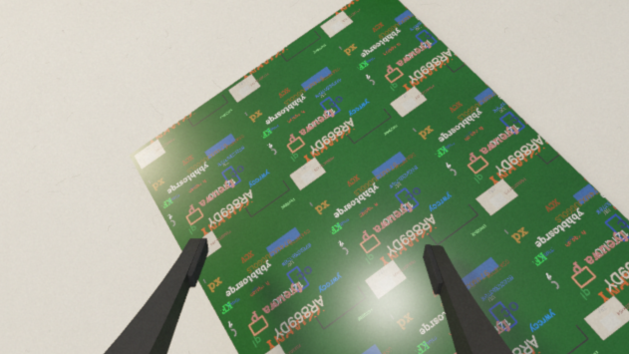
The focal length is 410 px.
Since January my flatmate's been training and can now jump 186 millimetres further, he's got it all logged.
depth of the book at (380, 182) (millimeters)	164
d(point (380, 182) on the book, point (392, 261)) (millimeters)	31
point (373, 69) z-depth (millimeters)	181
